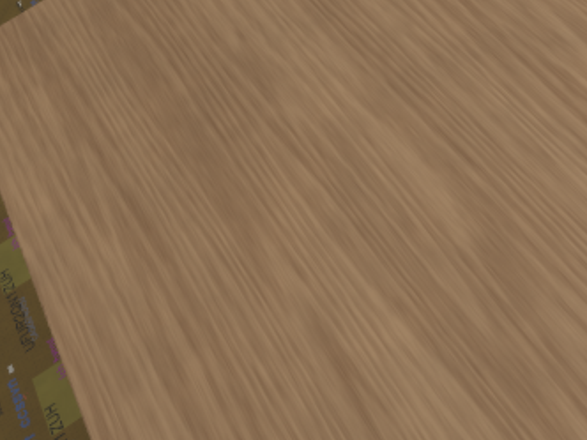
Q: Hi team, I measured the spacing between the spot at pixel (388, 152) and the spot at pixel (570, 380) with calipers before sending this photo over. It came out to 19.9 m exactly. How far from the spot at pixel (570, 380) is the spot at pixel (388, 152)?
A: 19.9 m can't be right. It looks like about 19.9 cm.
